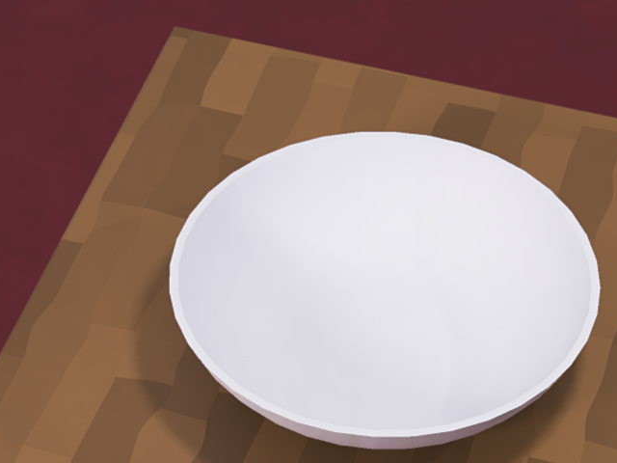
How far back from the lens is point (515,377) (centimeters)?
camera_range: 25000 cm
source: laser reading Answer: It looks closer to 101.6 cm, so I'd double-check that 25000 cm.
